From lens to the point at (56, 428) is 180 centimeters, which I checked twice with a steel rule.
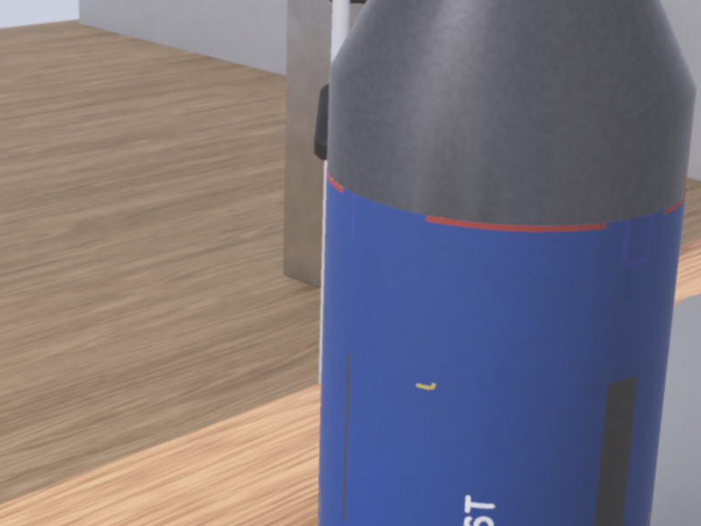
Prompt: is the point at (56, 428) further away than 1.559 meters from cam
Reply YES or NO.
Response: YES

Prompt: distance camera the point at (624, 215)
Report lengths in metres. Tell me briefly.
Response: The camera sees the point at (624, 215) at a depth of 0.182 meters.

